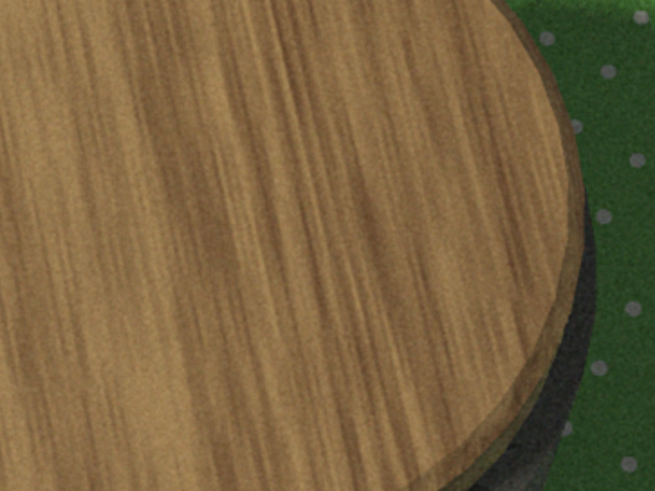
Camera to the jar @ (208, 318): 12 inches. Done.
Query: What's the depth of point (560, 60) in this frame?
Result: 17.8 inches.
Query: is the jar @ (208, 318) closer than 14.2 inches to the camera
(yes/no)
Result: Yes.
